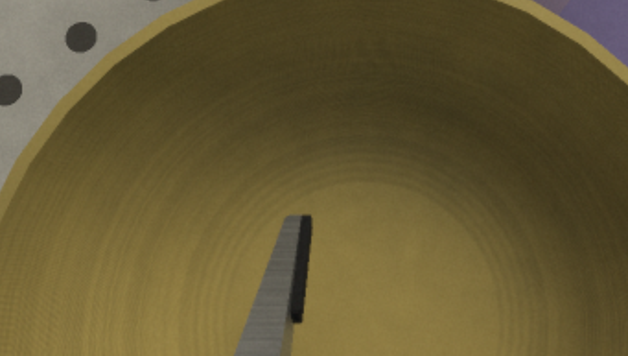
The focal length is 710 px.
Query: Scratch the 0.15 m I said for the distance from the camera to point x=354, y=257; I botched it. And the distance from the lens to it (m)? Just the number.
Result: 0.19
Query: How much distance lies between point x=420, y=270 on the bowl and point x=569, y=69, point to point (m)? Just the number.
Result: 0.065
